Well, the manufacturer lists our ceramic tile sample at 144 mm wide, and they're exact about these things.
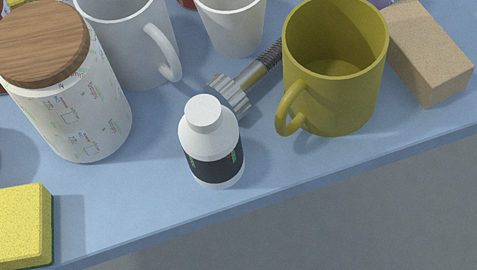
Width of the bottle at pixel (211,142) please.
Looks like 50 mm.
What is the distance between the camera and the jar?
501 mm.
